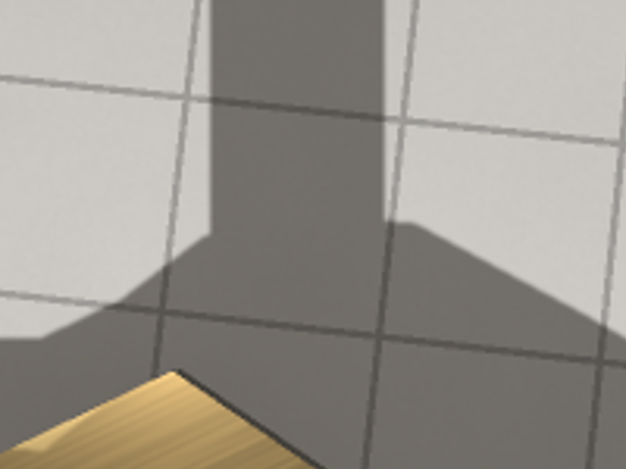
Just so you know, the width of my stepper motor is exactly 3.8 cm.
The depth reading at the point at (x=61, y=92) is 15 cm.
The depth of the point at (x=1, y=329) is 15 cm.
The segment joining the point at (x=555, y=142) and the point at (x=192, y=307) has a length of 4 cm.
